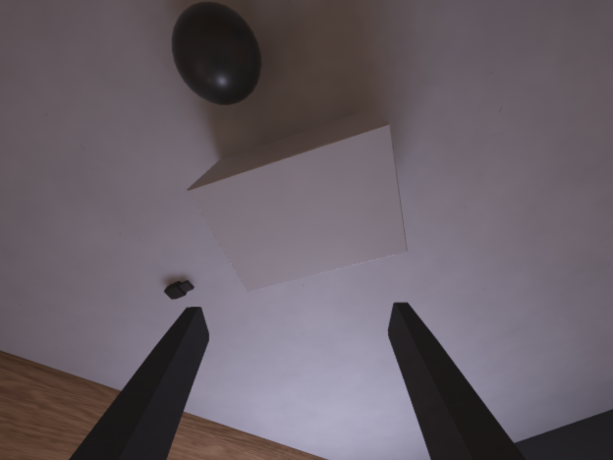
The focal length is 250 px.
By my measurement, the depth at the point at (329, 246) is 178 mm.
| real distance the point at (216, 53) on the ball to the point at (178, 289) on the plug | 239 mm |
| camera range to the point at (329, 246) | 178 mm |
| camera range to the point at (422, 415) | 66 mm |
